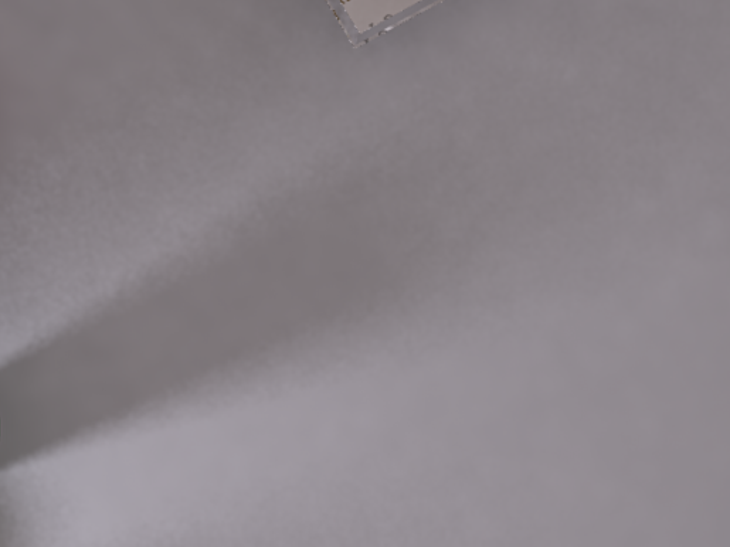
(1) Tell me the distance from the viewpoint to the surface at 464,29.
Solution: 1.33 metres
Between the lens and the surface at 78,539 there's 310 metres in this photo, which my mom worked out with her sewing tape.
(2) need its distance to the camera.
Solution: 310 metres can't be right. It looks like about 1.25 metres.
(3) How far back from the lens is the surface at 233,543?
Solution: 1.26 metres
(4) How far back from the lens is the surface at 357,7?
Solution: 1.29 metres
